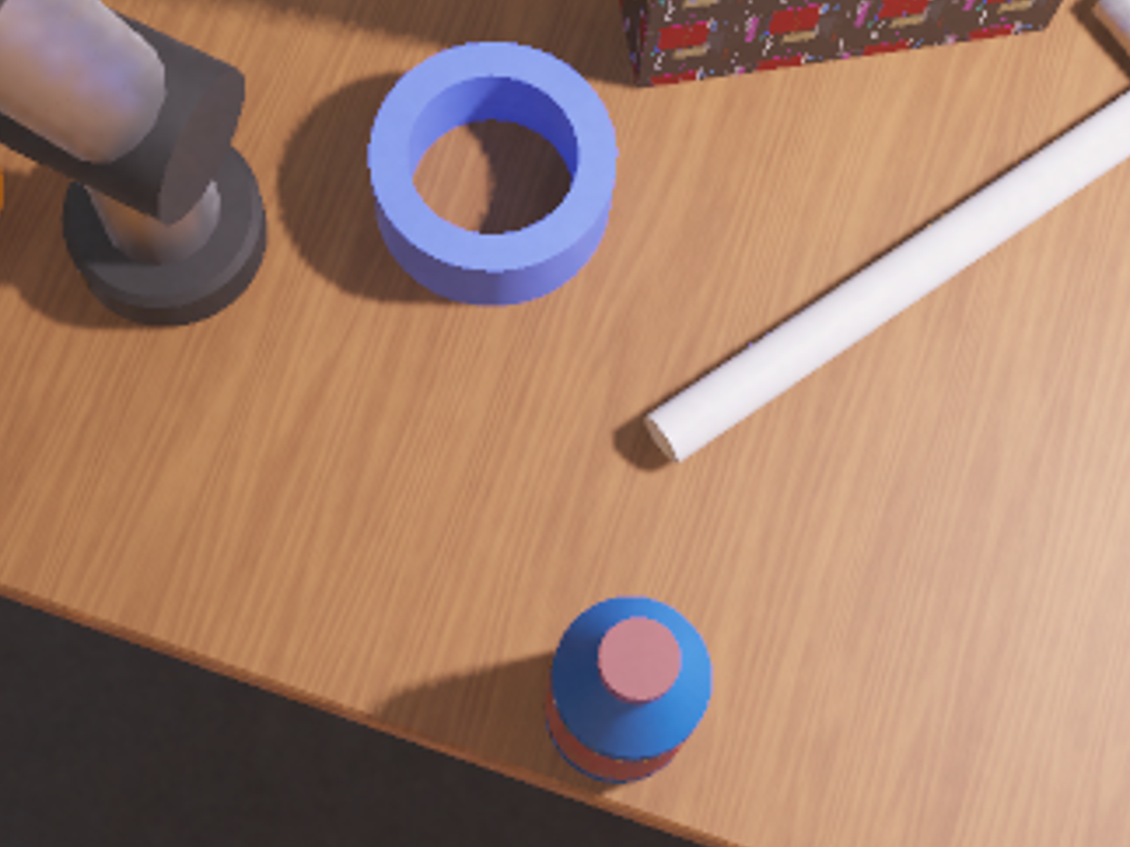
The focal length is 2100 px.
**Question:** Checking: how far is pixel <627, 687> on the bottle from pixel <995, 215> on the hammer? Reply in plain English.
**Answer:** As the crow flies, pixel <627, 687> on the bottle to pixel <995, 215> on the hammer is 12.1 inches.

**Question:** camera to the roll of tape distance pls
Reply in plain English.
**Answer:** Relative to the camera, the roll of tape sits at a depth of 38 inches.

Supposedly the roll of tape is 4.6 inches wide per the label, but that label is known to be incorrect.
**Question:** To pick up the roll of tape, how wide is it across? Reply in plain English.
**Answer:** Width-wise, the roll of tape comes in at 4.2 inches.

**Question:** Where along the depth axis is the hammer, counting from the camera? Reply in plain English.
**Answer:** The z-distance from the camera to the hammer is 37.2 inches.

